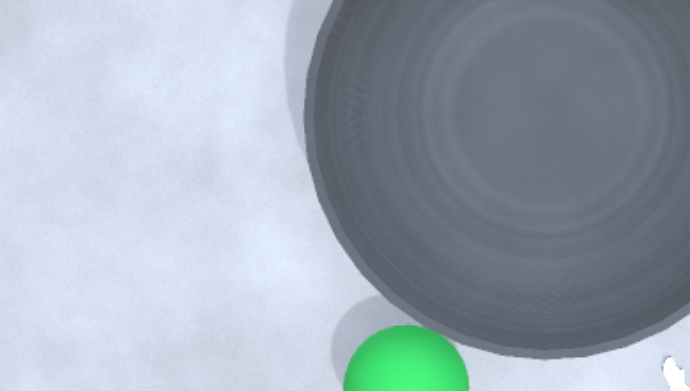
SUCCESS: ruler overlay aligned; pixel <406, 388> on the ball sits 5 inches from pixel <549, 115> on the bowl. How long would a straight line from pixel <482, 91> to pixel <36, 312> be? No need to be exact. approximately 8 inches
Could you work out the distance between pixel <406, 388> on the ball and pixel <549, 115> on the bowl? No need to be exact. 5 inches
